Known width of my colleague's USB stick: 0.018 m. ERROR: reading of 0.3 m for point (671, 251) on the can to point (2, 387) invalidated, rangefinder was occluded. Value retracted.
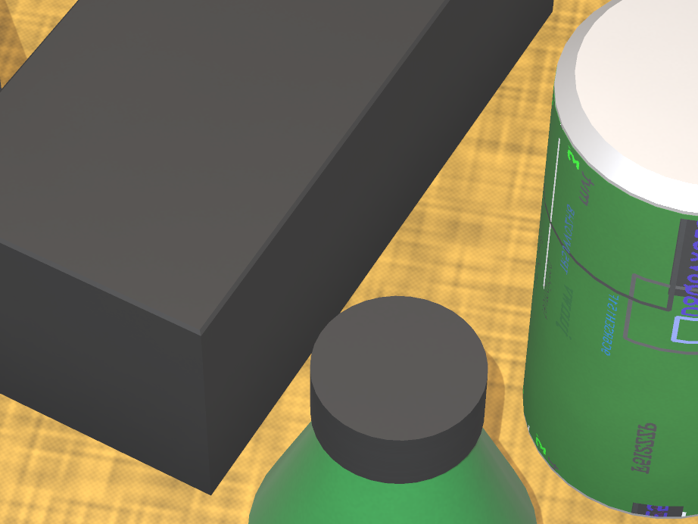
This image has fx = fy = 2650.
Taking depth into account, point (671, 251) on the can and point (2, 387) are 0.185 m apart.
